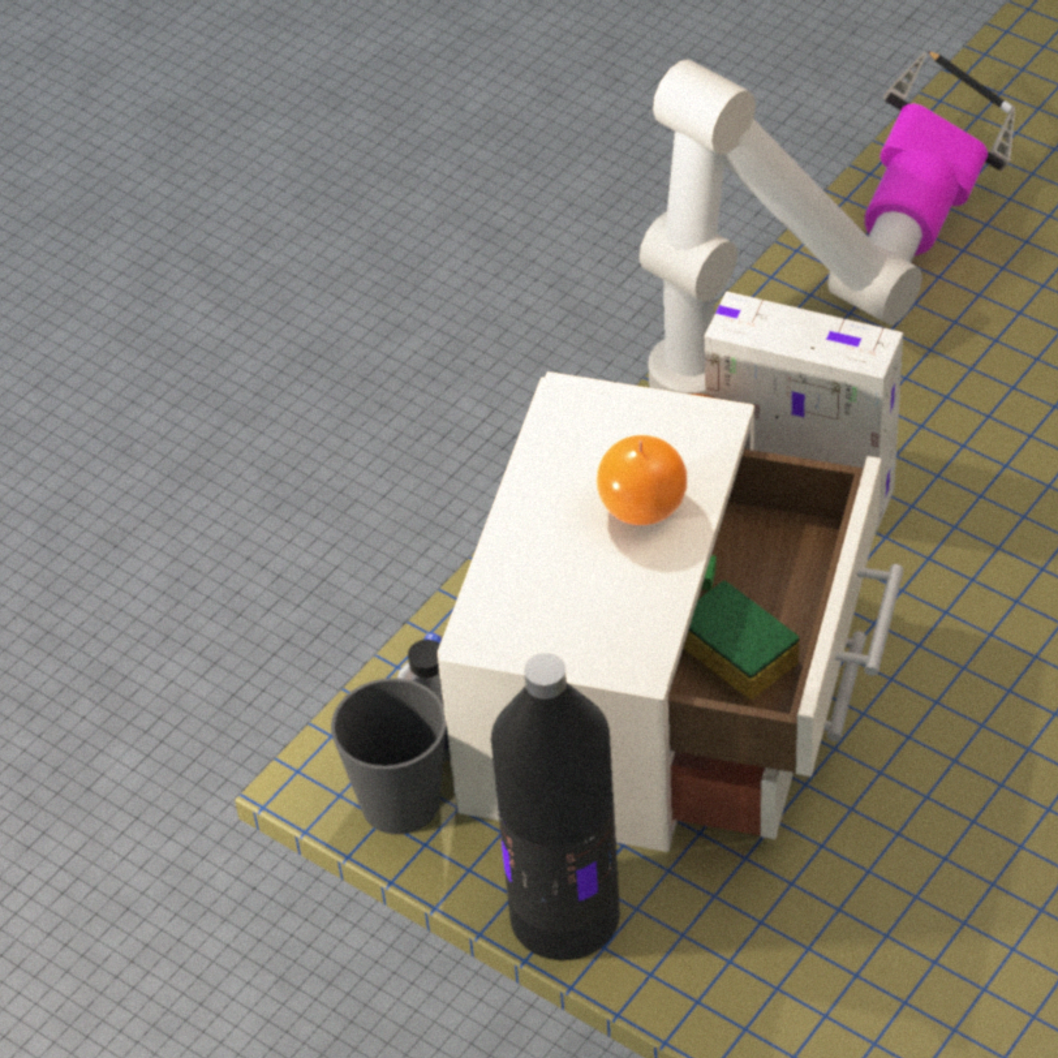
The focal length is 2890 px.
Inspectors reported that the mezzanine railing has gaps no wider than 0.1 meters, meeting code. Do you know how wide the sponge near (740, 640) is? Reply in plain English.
0.09 meters or so.
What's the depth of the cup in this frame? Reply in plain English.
Its depth is about 2.37 meters.
